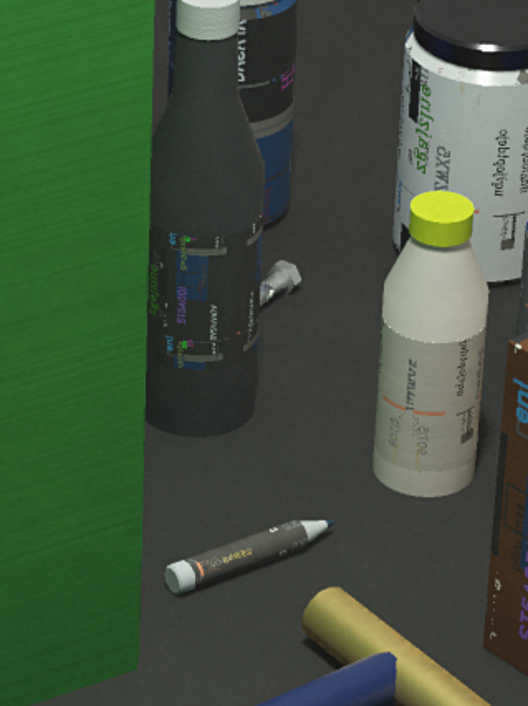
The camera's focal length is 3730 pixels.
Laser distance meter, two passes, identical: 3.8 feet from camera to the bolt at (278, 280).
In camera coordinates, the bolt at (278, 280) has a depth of 3.8 feet.
